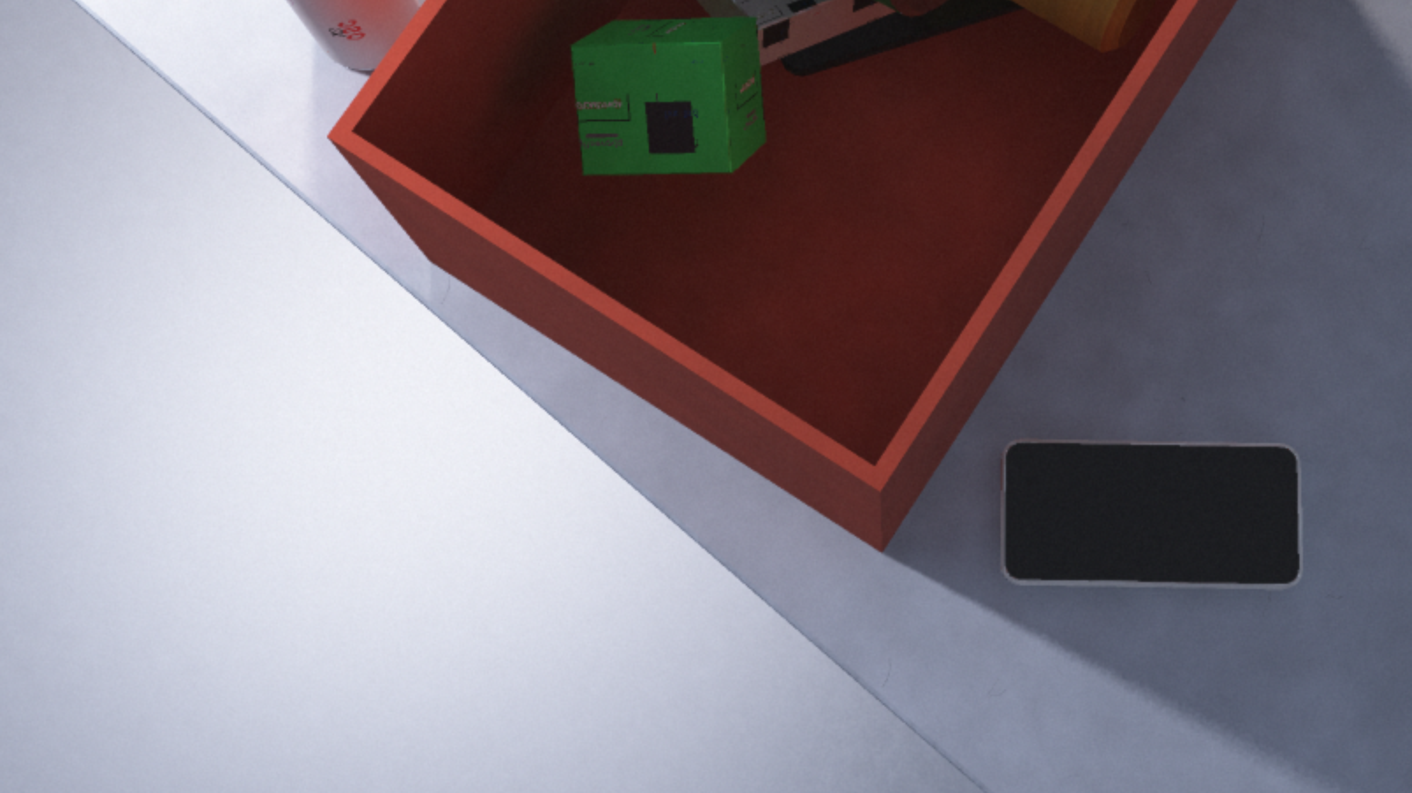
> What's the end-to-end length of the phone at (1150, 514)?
Approximately 140 millimetres.
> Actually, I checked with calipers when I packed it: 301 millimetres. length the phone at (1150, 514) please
301 millimetres.
